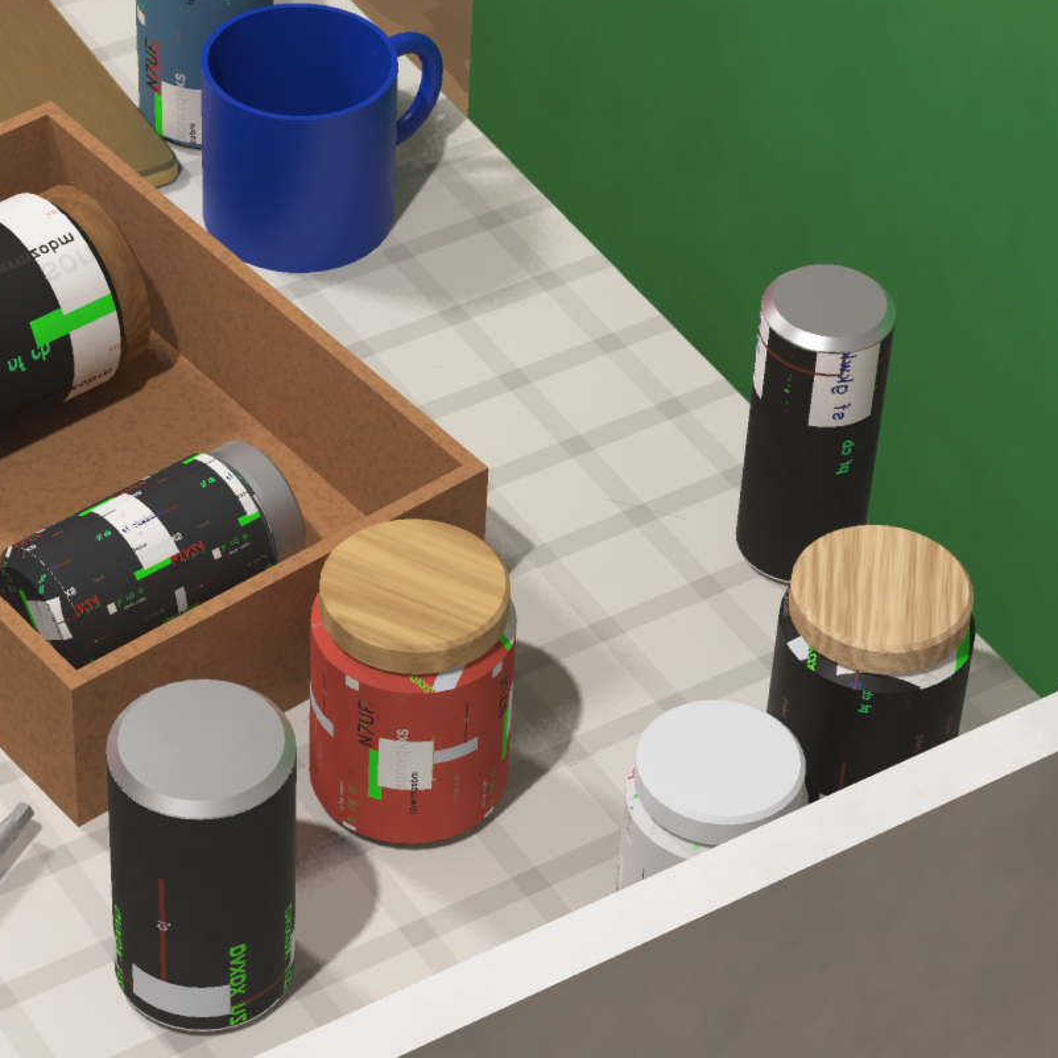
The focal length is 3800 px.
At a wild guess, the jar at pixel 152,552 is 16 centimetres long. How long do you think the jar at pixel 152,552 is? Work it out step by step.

Distance ≈ 149.6 cm
Opposite edges: (23, 618), (286, 479)
Size in pixels = sqrt((286 - 23)^2 + (618 - 479)^2) = 297 px
True size = distance * size in pixels / focal length = 149.6 * 297 / 3800 = 11.7 cm
